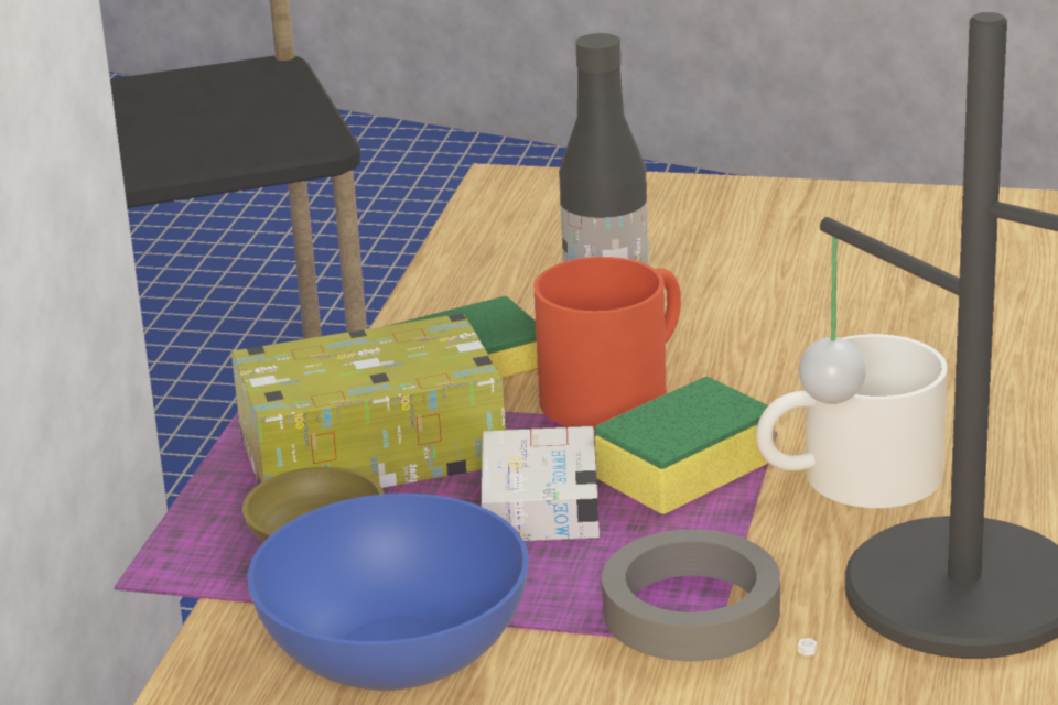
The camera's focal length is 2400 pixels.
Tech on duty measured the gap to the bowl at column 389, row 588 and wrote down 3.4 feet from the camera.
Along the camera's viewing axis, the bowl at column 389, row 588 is 3.4 feet out.
